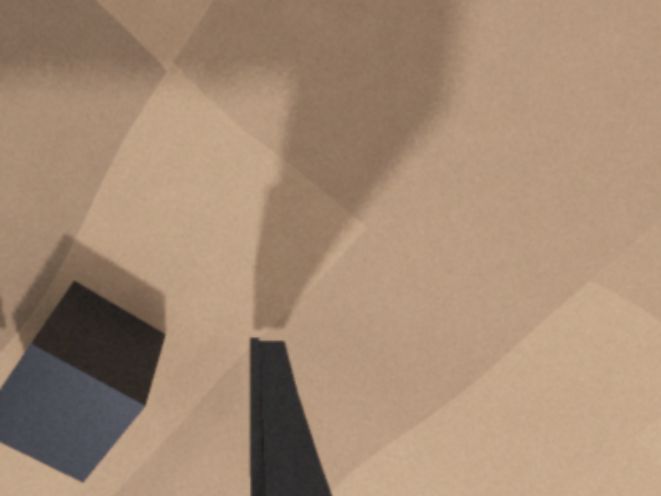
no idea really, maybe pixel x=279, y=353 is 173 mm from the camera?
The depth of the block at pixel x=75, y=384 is 103 mm.
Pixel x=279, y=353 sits 109 mm from the camera.
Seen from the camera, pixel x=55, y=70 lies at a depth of 102 mm.
